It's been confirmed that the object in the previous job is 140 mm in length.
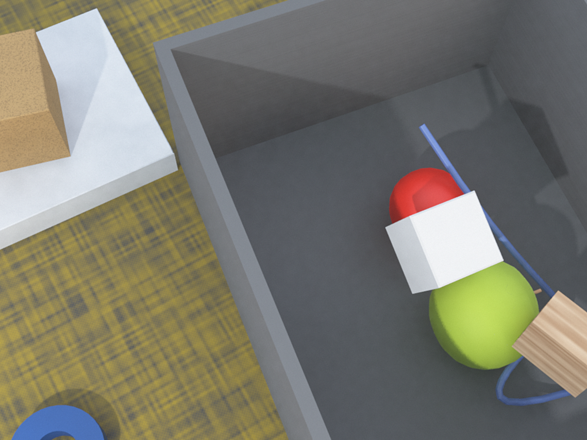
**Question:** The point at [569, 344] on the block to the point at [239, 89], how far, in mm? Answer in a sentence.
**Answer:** A straight line from the point at [569, 344] on the block to the point at [239, 89] would be 300 mm long.

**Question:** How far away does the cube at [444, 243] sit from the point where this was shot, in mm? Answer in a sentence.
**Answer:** The distance from the camera to the cube at [444, 243] is 556 mm.

